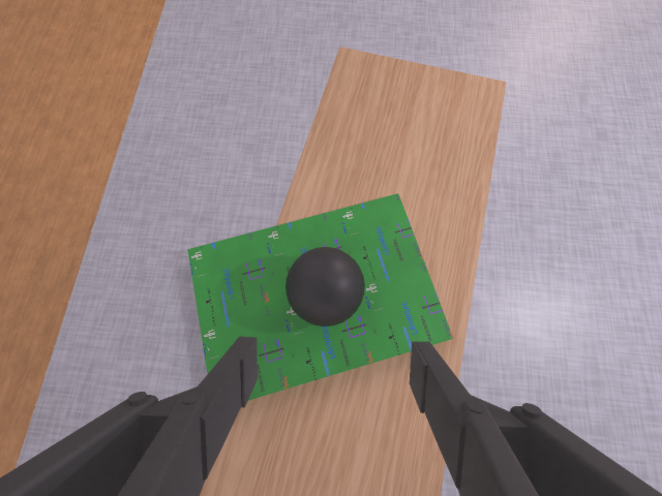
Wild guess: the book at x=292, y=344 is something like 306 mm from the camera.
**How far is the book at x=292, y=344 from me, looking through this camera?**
287 mm

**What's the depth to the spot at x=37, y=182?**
1237 mm

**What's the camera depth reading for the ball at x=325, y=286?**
235 mm

